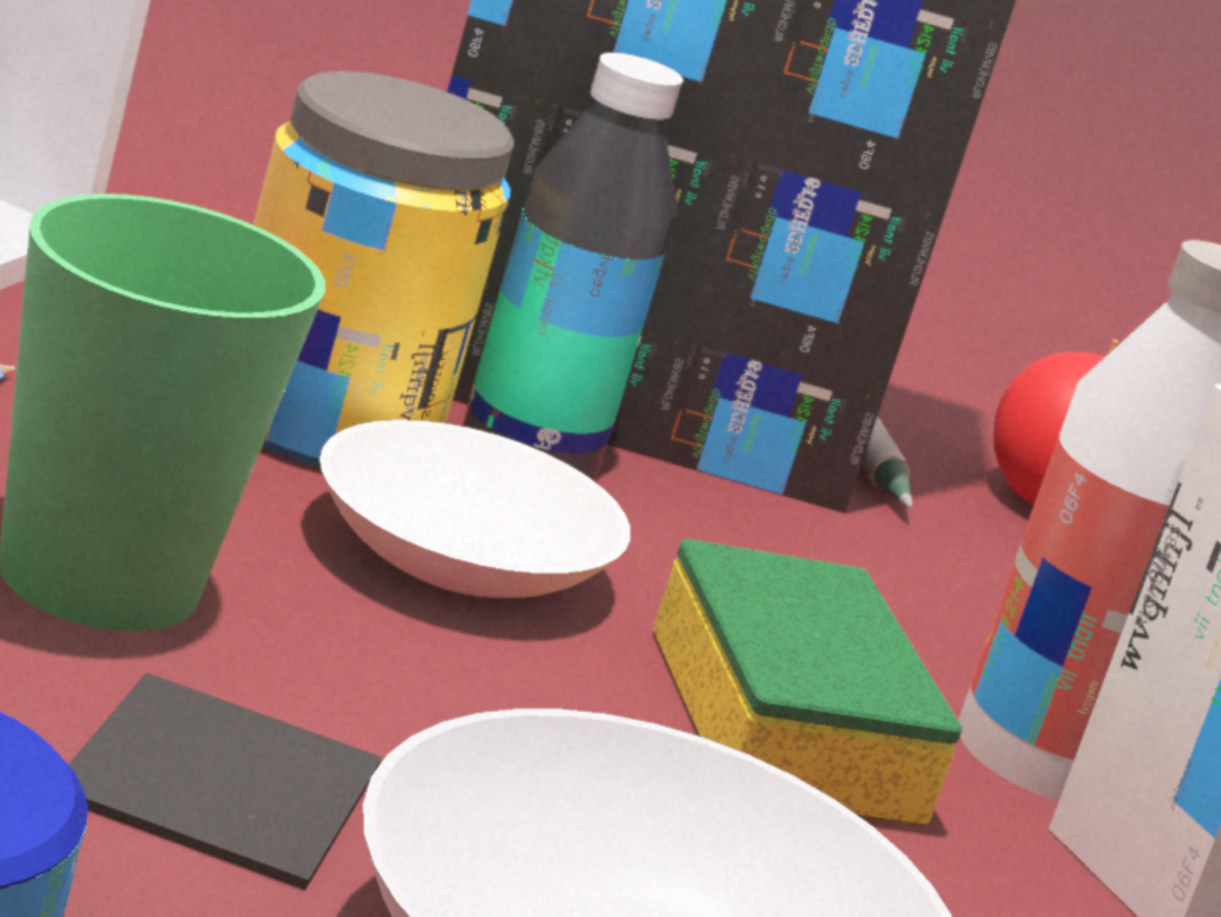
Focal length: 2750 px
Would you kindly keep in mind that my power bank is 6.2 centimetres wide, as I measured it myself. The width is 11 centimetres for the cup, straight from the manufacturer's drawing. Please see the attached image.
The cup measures 11 centimetres across.
